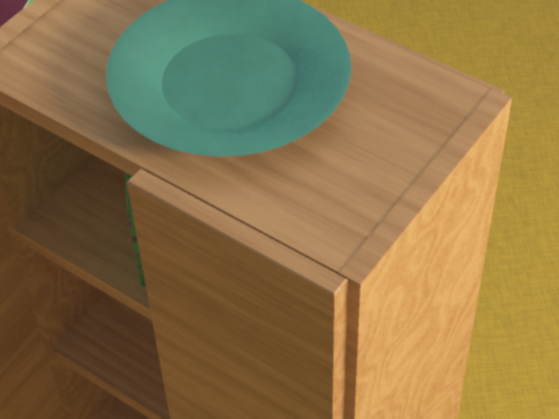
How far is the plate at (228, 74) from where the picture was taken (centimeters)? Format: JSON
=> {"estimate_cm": 82.1}
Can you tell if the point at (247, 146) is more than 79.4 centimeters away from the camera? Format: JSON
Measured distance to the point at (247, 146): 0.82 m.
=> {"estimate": true}
